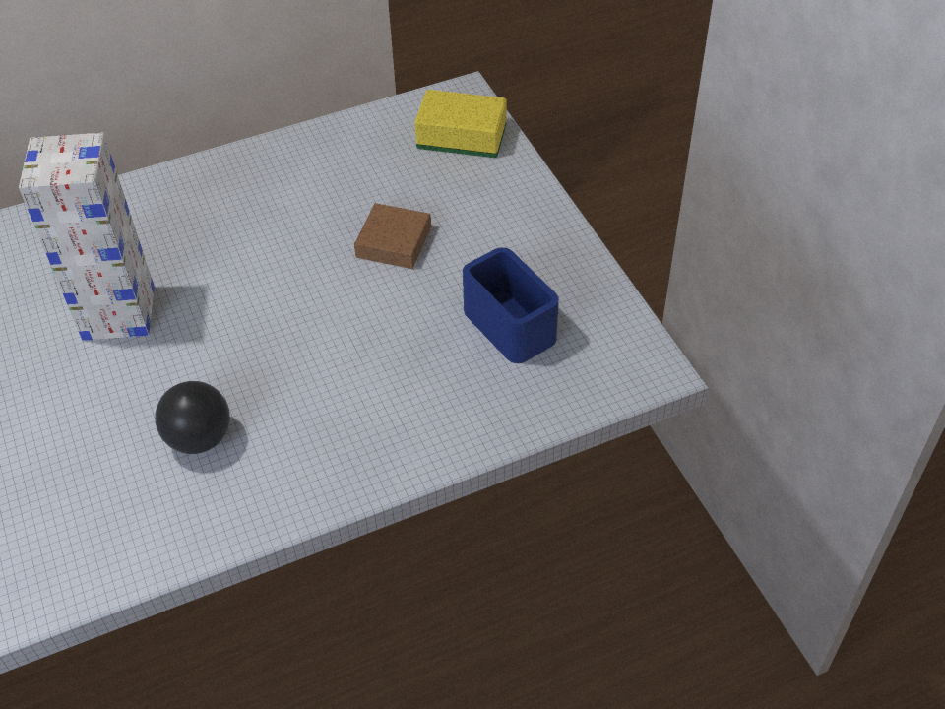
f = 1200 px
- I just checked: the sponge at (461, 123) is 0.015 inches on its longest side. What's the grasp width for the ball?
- 2.6 inches
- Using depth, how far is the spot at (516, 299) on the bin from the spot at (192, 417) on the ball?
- 13.7 inches
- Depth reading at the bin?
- 47.9 inches
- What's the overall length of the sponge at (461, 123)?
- That 0.015 inches doesn't fit this picture. I'd estimate 3.9 inches.
